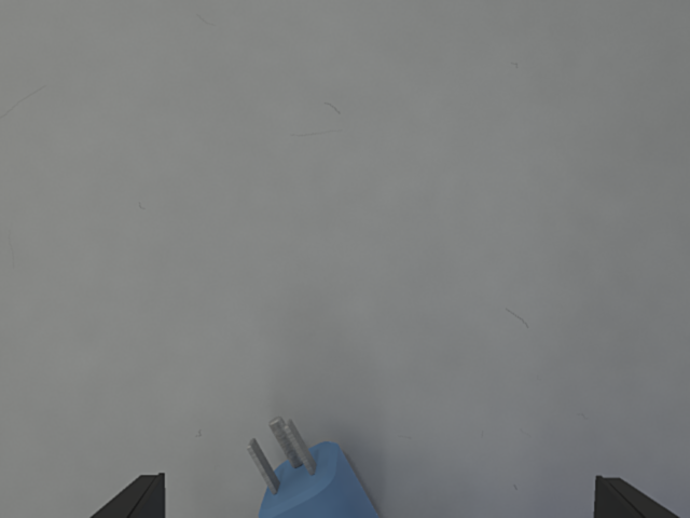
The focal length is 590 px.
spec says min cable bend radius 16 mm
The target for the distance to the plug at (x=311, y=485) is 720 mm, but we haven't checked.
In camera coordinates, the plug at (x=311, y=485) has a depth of 169 mm.
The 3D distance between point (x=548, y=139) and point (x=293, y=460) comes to 130 mm.
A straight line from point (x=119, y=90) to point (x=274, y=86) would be 51 mm long.
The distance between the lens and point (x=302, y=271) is 196 mm.
